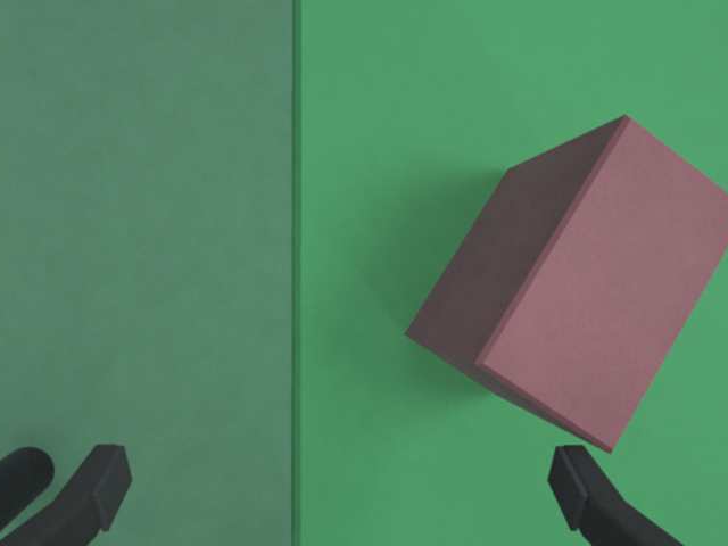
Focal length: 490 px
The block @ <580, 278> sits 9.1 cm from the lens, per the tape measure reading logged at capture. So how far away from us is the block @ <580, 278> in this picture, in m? 0.091 m
